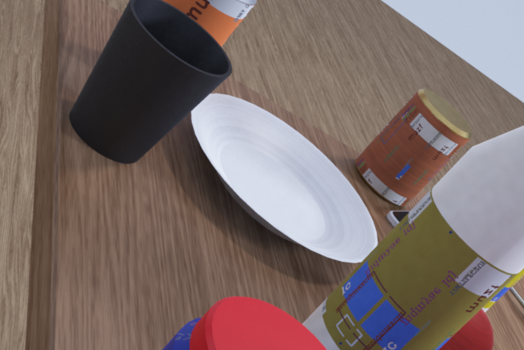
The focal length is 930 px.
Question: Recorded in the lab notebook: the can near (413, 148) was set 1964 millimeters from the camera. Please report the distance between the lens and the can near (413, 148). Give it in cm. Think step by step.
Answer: Distance ≈ 196.4 cm (given)
So the depth is 196.4 cm.
